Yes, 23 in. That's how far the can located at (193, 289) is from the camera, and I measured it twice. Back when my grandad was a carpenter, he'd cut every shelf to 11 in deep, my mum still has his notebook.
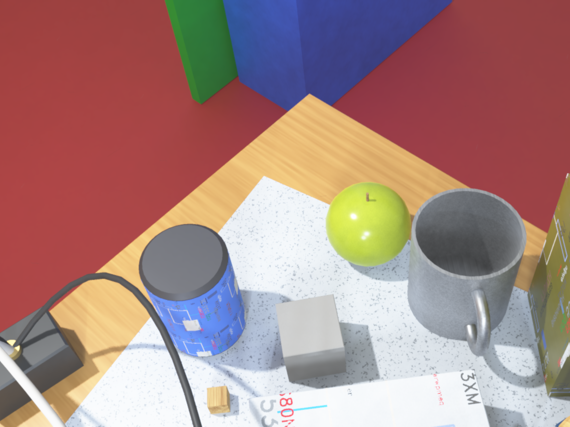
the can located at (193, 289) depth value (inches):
23
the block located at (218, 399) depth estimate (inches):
24.7
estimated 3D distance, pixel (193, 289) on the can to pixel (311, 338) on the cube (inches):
4.3
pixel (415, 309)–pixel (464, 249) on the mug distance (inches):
3.2
